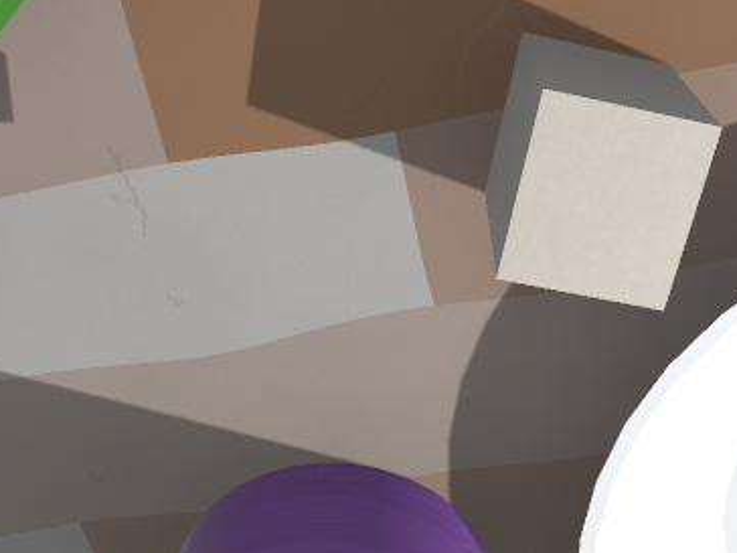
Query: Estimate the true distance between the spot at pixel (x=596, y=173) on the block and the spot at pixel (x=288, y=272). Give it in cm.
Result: 7.1 centimetres
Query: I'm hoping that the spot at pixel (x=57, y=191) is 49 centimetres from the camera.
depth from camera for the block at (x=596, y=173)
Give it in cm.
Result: 16.1 centimetres
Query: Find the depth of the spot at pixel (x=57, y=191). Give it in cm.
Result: 20.8 centimetres
